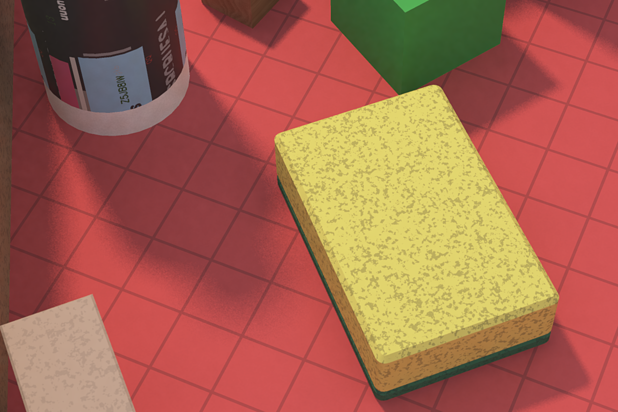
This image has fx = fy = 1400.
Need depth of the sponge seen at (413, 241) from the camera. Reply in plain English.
49.6 cm, roughly.
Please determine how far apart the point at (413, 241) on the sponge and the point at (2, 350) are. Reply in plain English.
Close to 15.1 cm.
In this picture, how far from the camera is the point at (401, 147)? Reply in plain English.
Somewhere near 52 cm.
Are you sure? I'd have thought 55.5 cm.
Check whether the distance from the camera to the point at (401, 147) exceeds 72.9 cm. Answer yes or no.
No
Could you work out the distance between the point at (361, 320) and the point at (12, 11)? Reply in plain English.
Around 22.4 cm, point to point.
